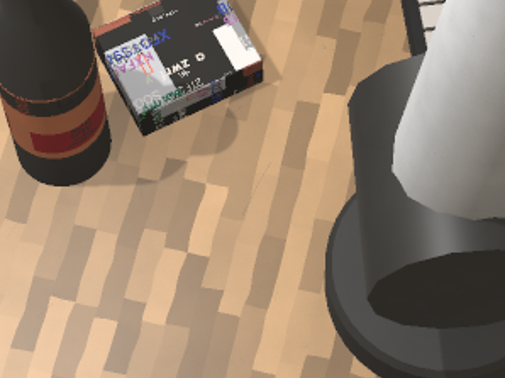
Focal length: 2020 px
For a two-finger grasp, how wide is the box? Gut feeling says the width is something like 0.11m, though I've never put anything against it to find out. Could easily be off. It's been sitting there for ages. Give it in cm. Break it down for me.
Depth: about 127.4 cm
Opposite edges: (115, 84), (241, 26)
Span in the image = sqrt((241 - 115)^2 + (84 - 26)^2) = 139 px
True span = depth * span in the image / focal length = 127.4 * 139 / 2020 = 8.8 cm
